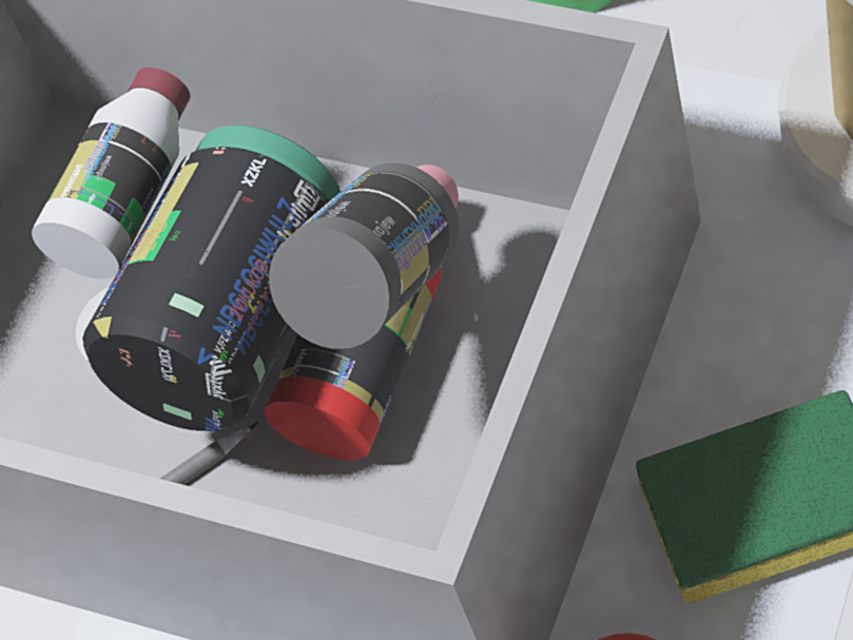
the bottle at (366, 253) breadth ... 59 mm
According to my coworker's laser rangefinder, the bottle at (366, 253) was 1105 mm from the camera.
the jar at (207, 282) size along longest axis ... 154 mm
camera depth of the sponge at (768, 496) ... 1173 mm
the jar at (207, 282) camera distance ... 1156 mm
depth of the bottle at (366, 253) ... 1105 mm
